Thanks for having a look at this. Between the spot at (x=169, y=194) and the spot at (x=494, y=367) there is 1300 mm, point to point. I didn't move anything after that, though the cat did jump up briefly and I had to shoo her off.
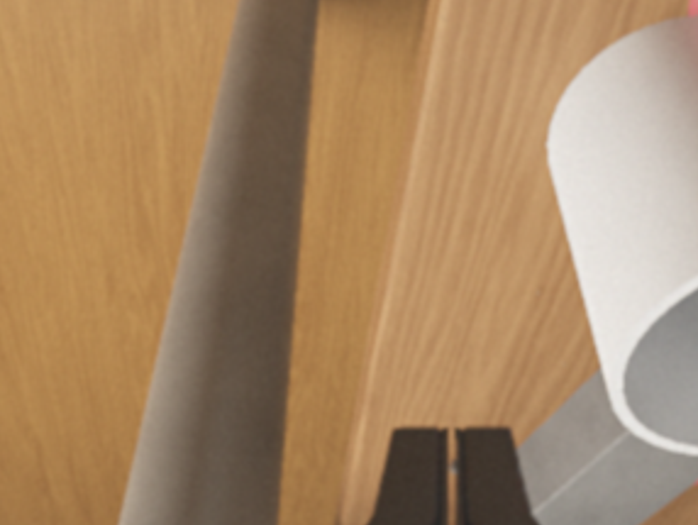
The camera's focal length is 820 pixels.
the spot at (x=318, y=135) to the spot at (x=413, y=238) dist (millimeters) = 1198
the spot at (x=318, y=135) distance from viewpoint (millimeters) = 1560
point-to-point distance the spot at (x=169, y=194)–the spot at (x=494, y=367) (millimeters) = 1300
